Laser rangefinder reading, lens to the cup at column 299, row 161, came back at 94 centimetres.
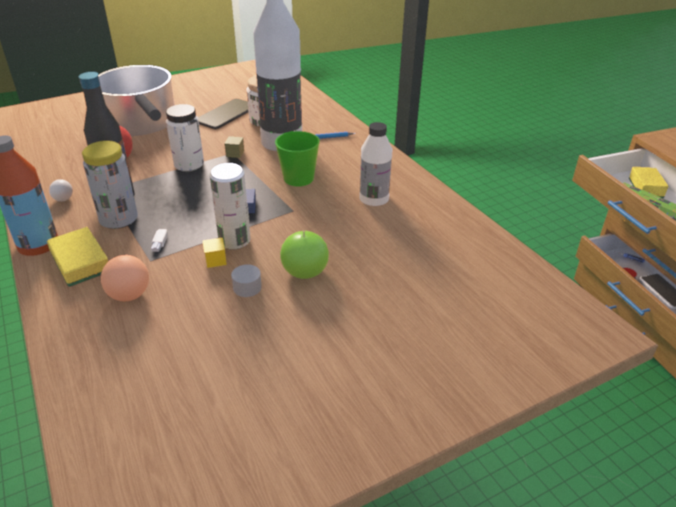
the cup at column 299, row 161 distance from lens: 94 centimetres.
